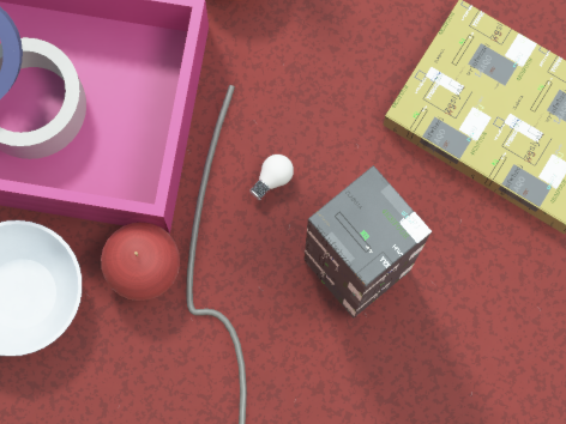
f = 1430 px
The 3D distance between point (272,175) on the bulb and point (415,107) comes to 14.3 cm.
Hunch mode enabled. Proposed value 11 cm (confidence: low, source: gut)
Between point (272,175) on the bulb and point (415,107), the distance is 14.3 cm.
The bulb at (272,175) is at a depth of 128.1 cm.
